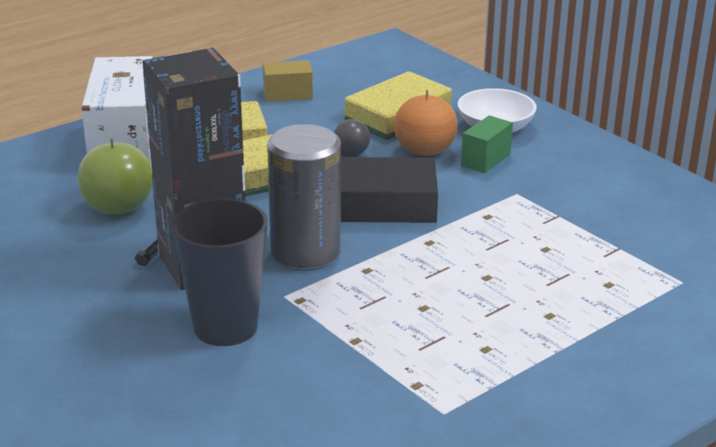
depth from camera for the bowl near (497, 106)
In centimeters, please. 144.6cm
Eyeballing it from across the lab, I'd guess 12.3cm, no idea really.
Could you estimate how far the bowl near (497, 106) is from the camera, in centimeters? 144.6cm
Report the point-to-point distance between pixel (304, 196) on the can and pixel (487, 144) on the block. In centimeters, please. 26.9cm
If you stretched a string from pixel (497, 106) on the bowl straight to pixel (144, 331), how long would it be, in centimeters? 54.9cm
